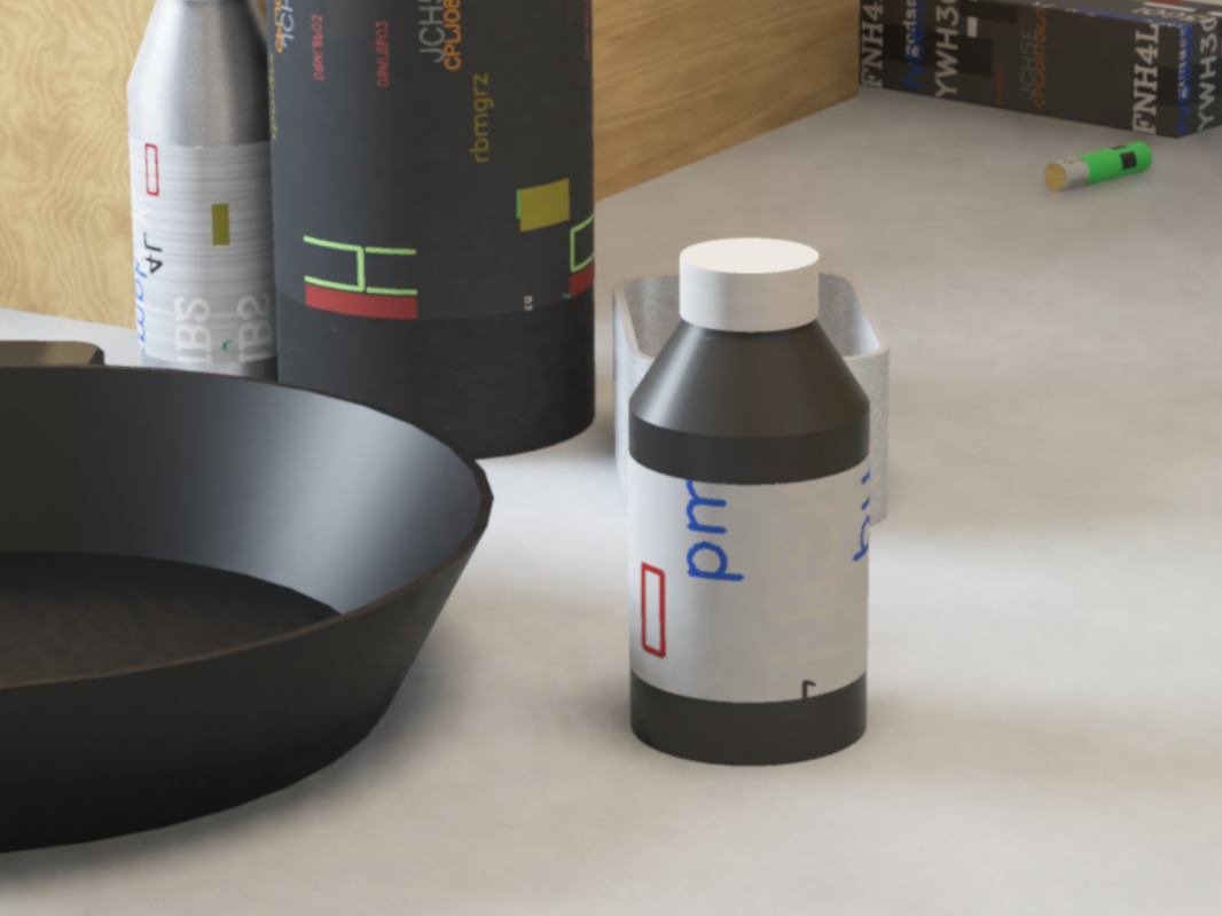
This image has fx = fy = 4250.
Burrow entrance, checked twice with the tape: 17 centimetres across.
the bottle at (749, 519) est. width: 5.2 centimetres
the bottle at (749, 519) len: 11.5 centimetres
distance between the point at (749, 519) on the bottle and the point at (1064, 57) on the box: 65.6 centimetres
